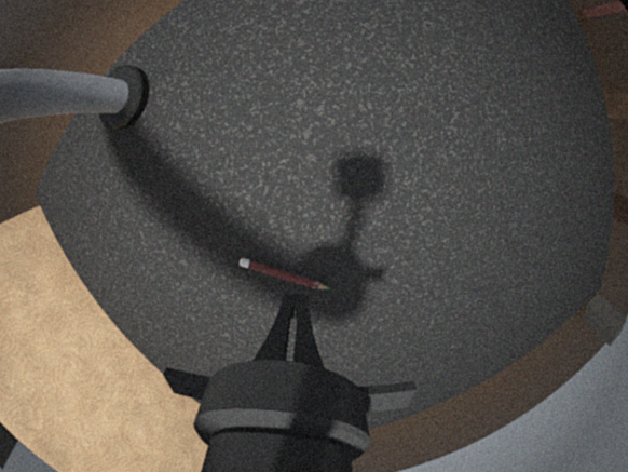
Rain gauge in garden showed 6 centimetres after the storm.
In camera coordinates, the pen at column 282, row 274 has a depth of 31.1 centimetres.
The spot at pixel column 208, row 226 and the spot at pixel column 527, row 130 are 47.8 centimetres apart.
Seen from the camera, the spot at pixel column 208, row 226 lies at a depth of 29.7 centimetres.
